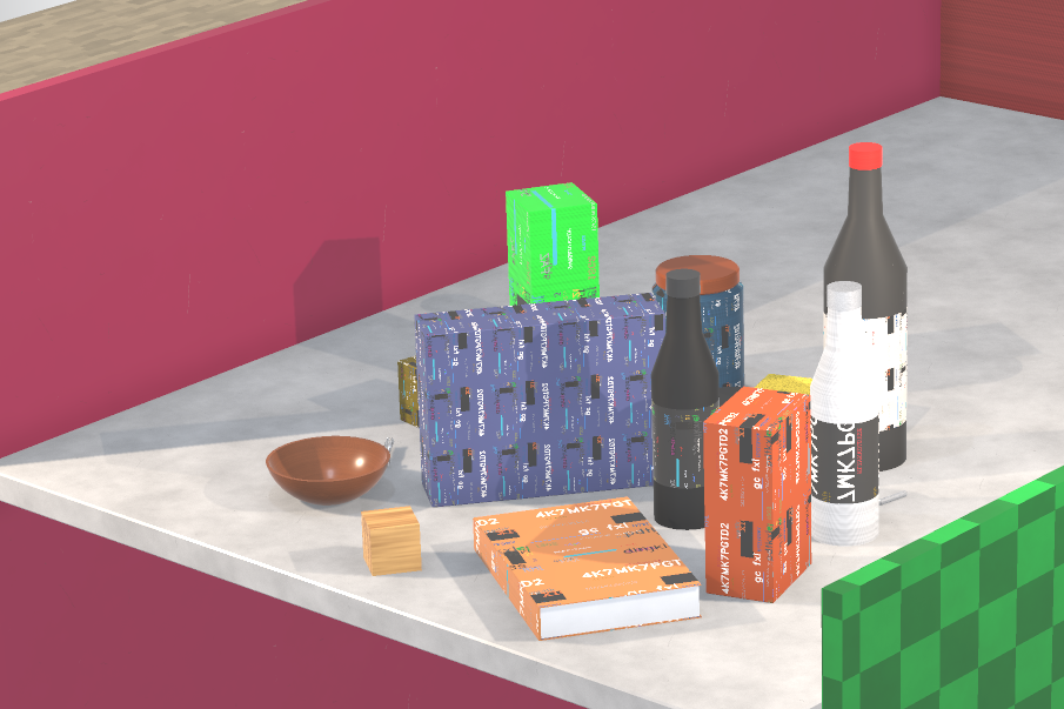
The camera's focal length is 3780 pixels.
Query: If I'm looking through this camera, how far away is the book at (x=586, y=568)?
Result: approximately 3.23m
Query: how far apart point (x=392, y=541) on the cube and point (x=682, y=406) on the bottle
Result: approximately 0.28m
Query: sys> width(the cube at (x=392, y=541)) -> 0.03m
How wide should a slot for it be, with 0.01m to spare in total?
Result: 0.04m
